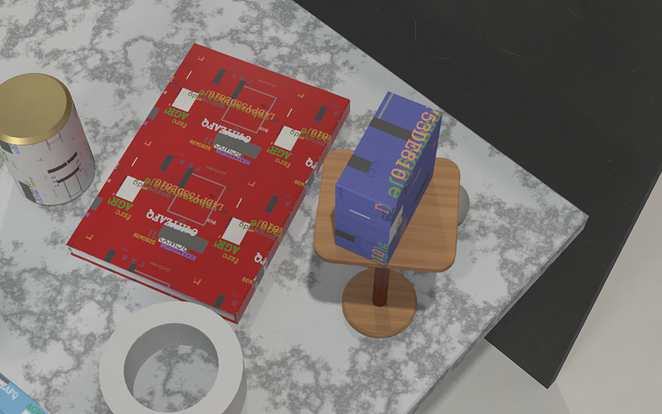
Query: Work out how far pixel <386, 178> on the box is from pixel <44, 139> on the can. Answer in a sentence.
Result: The Euclidean distance from pixel <386, 178> on the box to pixel <44, 139> on the can measures 340 mm.
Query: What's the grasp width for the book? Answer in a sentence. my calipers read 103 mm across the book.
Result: The book has a width of 103 mm.
